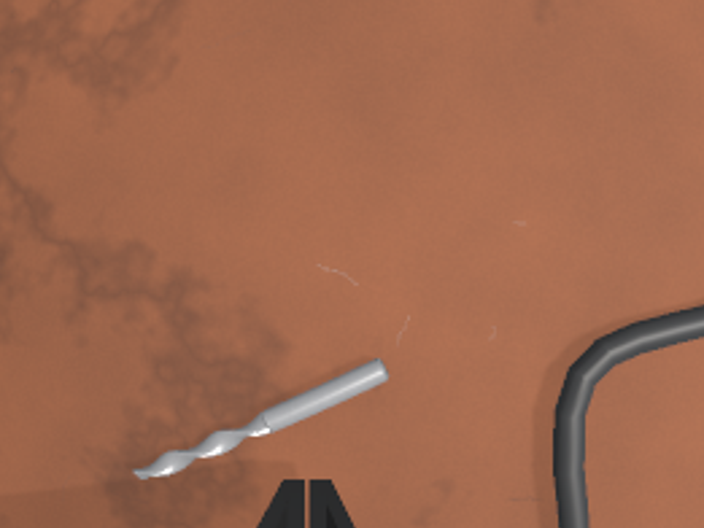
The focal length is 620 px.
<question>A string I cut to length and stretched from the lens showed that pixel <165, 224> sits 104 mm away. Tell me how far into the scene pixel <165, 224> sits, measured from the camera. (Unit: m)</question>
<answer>0.104</answer>
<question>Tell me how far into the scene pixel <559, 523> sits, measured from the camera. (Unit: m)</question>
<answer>0.097</answer>
